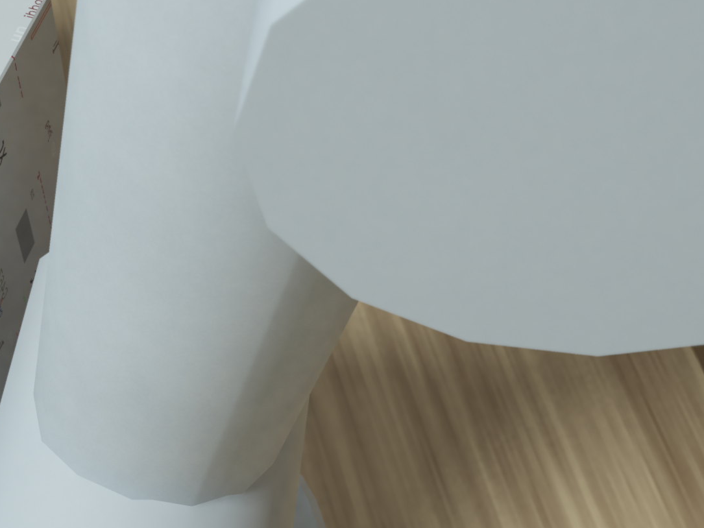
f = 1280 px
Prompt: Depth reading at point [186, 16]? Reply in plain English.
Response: The camera is 213mm from point [186, 16].

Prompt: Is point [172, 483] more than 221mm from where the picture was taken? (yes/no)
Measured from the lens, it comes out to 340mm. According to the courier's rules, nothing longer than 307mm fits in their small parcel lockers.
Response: Yes.

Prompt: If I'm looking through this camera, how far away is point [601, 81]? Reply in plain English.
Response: The camera is 156mm from point [601, 81].

